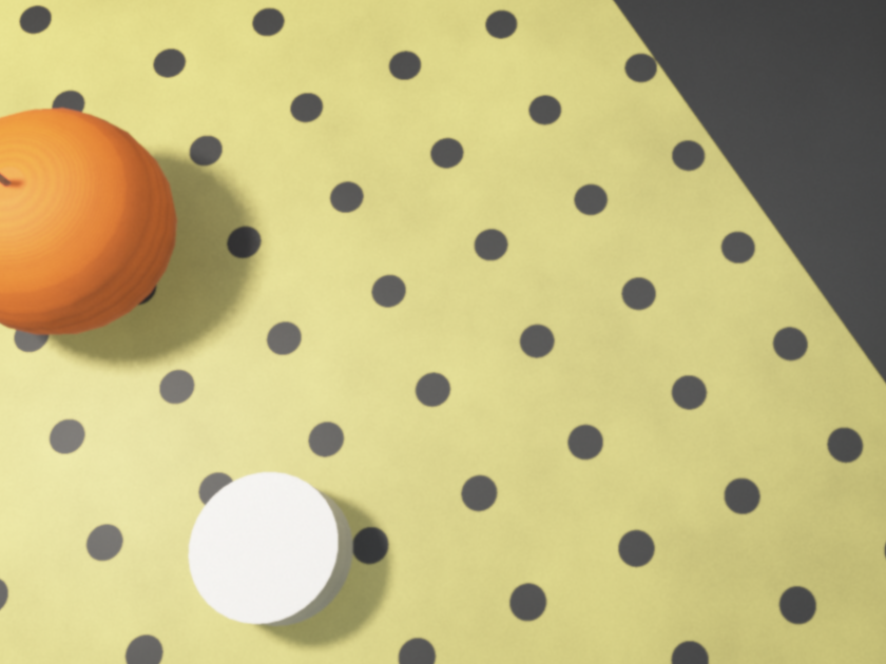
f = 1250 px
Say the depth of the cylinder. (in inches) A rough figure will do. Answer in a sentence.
The range from the camera to the cylinder is 16 in.
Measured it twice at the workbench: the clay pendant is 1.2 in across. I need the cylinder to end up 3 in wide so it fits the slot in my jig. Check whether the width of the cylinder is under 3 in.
yes
